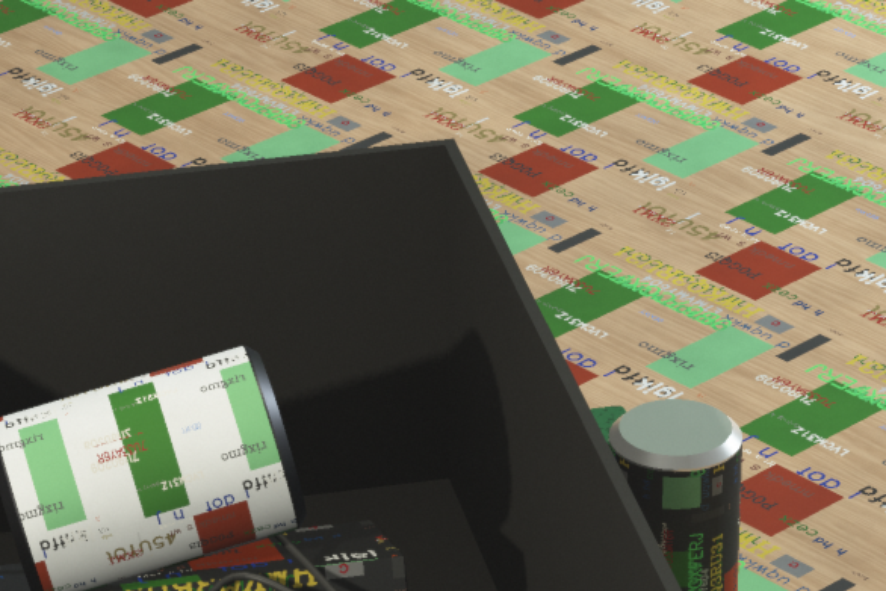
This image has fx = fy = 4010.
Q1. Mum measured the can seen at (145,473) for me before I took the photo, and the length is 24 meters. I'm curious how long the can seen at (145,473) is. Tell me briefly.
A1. 24 meters can't be right. It looks like about 0.11 meters.

